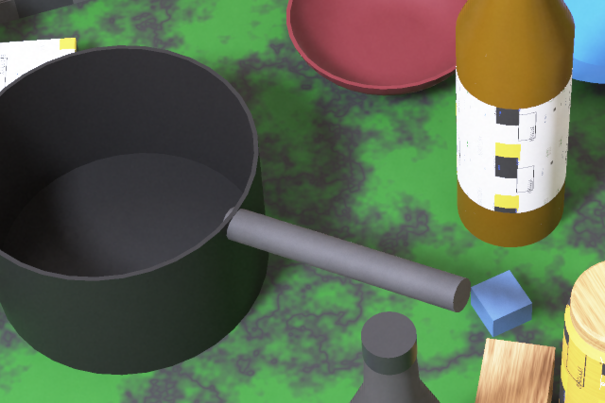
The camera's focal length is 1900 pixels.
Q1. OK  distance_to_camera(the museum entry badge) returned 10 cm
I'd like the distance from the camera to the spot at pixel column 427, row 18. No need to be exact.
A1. 147 cm

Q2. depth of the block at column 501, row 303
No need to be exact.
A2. 128 cm

